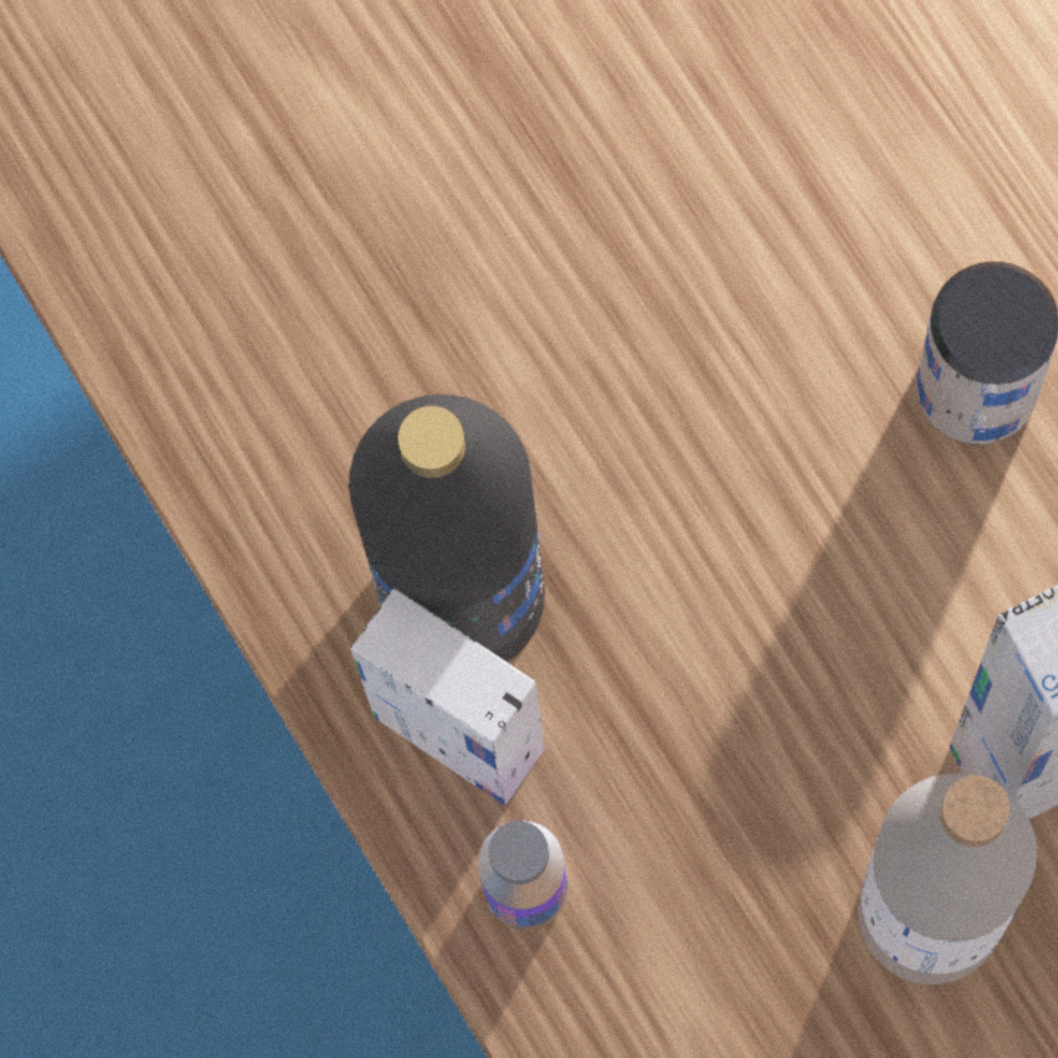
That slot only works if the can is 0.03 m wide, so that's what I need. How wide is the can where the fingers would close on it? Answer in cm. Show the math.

Distance from the camera ≈ 200.4 cm
Edge pixels: (927, 333), (1045, 372)
Apparent size = √((1045 − 927)² + (372 − 333)²) = 124 px
Focal length ≈ 3920 px
Physical size = distance from the camera × apparent size / focal length = 200.4 × 124 / 3920 = 6.3 cm
